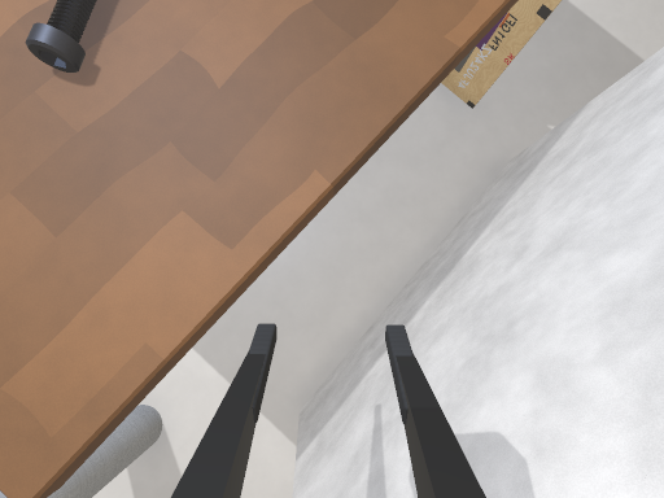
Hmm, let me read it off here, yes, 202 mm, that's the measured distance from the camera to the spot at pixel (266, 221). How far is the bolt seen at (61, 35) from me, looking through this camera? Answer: 190 mm
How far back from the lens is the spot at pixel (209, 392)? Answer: 766 mm
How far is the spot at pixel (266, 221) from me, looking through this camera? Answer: 202 mm
